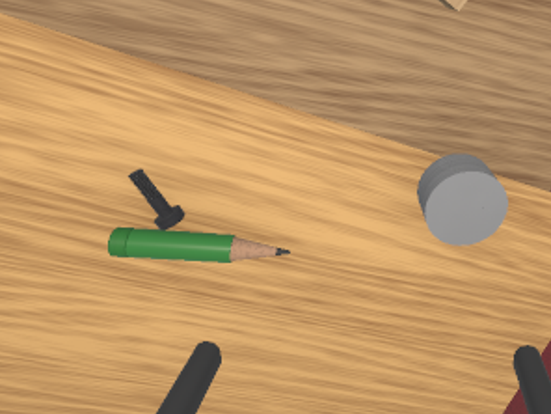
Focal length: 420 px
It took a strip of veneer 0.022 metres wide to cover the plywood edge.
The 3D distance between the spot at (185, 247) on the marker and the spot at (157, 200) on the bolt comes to 0.03 metres.
